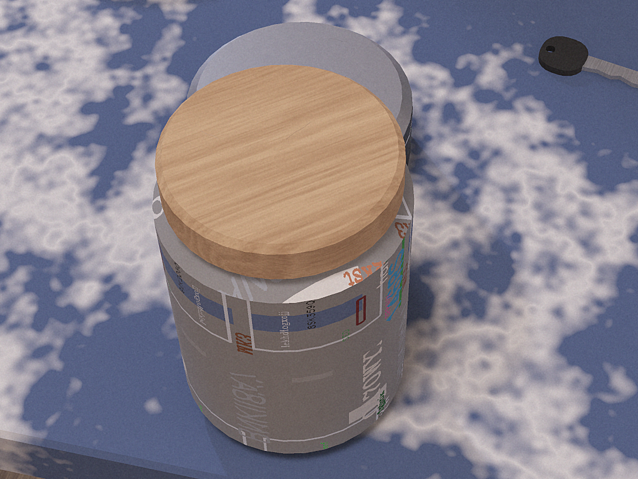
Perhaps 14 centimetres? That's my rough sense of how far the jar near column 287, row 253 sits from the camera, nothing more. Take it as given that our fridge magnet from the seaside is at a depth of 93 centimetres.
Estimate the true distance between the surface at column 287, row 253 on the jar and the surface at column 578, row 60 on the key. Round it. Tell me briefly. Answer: Somewhere around 24 centimetres.
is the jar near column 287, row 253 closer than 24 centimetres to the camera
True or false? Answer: False
